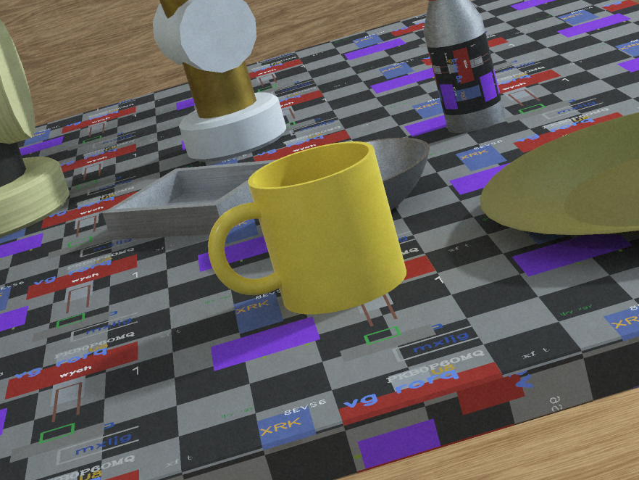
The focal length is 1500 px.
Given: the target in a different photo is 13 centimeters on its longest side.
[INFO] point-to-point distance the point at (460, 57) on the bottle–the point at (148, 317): 35.1 centimeters.
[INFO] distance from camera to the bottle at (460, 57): 116.6 centimeters.
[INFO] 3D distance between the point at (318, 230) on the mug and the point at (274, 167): 7.4 centimeters.
